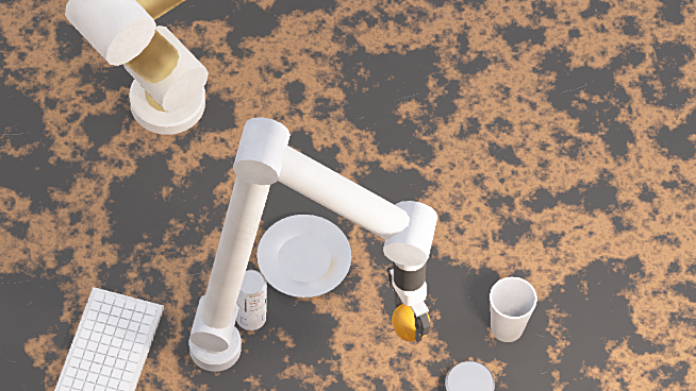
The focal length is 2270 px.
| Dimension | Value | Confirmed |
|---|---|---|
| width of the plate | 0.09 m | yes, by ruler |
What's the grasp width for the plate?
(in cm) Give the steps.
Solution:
Physical span ≈ 9.0 cm (from the question)
No estimate is needed, so the answer is 9.0 cm.
